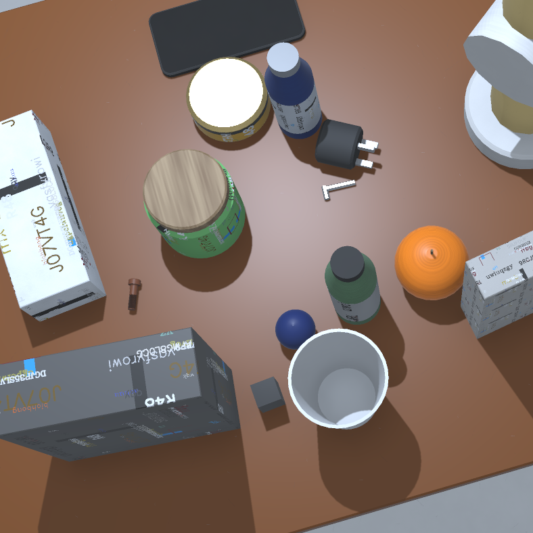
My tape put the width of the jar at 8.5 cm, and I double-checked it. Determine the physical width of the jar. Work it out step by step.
Real span: about 8.5 cm (given)
So the width is 8.5 cm.
